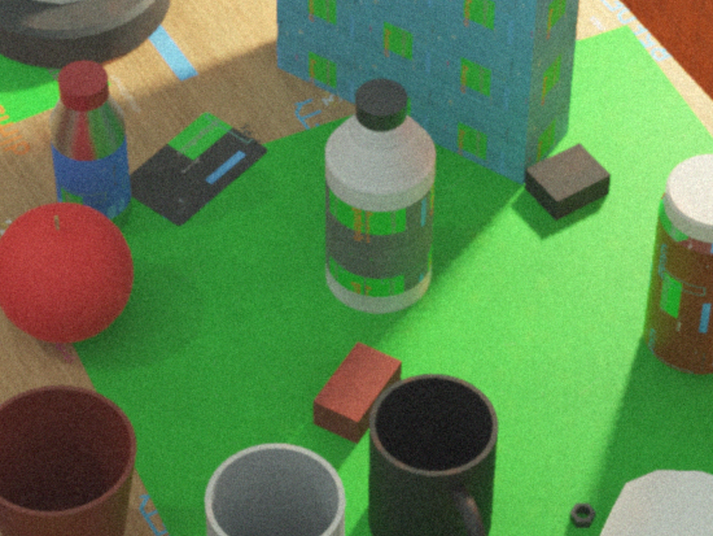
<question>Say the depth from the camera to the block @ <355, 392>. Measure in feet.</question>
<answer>5.3</answer>
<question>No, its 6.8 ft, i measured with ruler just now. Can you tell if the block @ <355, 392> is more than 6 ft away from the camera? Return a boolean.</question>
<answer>True</answer>
